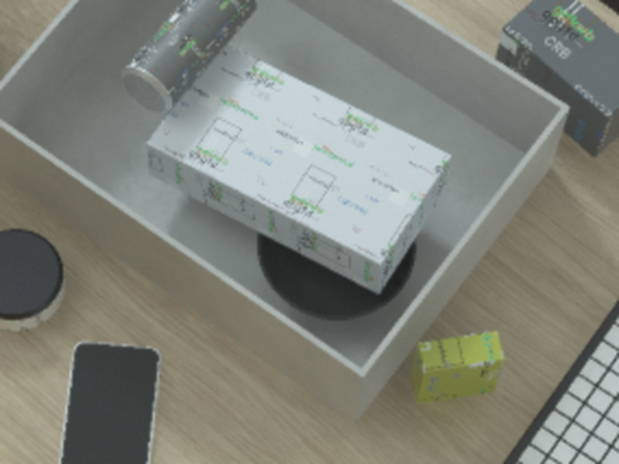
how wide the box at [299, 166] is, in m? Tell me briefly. The box at [299, 166] has a width of 0.13 meters.
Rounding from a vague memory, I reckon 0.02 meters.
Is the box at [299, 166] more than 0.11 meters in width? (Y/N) Y
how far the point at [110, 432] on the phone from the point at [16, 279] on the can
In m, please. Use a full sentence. Going straight from the point at [110, 432] on the phone to the point at [16, 279] on the can covers 0.15 meters.
